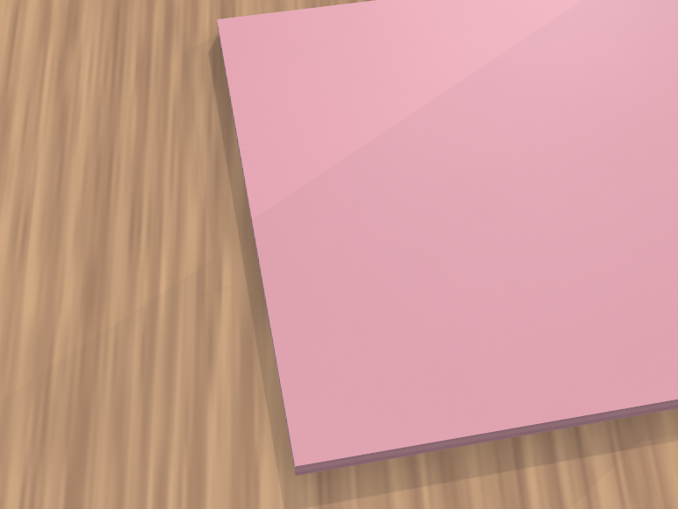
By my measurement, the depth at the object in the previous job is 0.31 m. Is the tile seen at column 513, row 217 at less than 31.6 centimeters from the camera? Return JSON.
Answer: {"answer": true}
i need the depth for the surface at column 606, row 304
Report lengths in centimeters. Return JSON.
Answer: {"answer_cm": 19.2}
